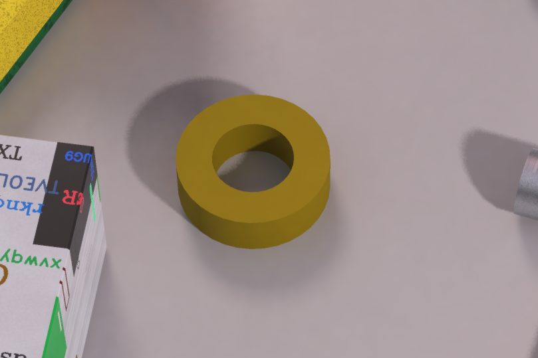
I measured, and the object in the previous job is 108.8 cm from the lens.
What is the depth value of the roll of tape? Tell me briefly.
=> The depth of the roll of tape is 103.9 cm.
